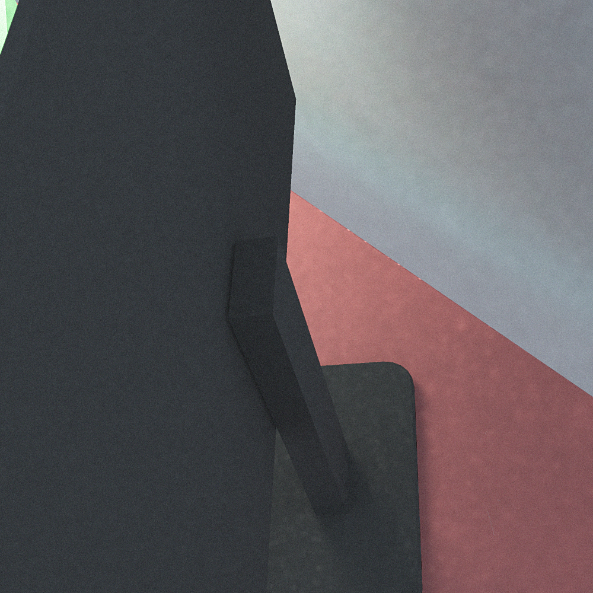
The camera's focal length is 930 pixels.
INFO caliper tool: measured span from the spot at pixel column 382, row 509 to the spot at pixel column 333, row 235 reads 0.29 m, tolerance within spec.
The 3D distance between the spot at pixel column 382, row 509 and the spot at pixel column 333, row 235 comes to 0.29 m.
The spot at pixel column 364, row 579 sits 0.678 m from the camera.
